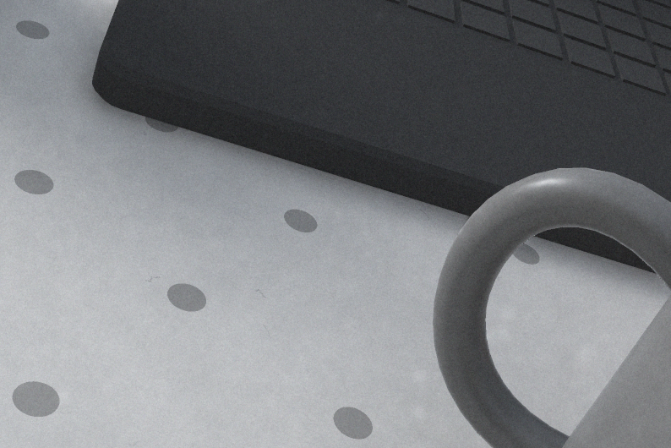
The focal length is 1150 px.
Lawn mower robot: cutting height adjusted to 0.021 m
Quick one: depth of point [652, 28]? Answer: 0.422 m
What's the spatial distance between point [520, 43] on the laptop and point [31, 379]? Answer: 0.214 m
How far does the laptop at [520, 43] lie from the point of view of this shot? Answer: 0.372 m
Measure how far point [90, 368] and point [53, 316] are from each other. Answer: 0.015 m
